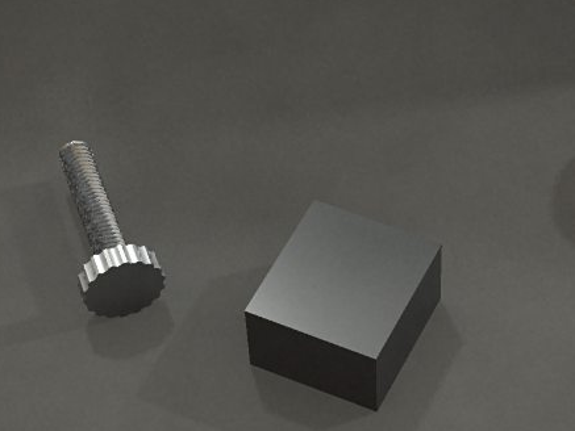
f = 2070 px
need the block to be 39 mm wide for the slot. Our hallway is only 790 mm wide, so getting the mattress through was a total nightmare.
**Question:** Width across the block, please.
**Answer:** 47 mm

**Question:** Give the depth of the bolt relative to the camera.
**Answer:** 574 mm

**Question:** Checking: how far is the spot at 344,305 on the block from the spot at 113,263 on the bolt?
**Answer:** 66 mm

